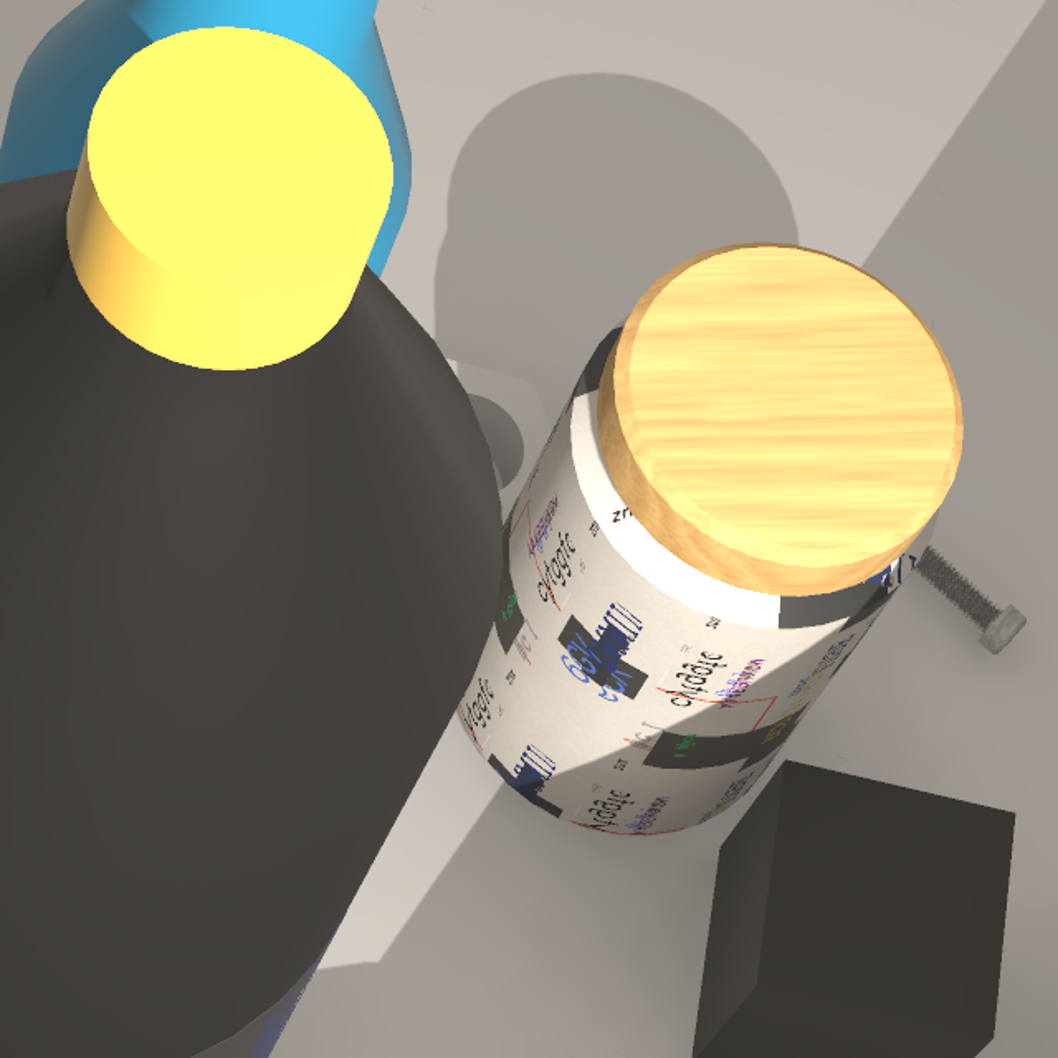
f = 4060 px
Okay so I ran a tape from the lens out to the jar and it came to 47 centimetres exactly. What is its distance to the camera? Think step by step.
Distance = 47.0 cm (from the question)
So the depth is 47.0 cm.
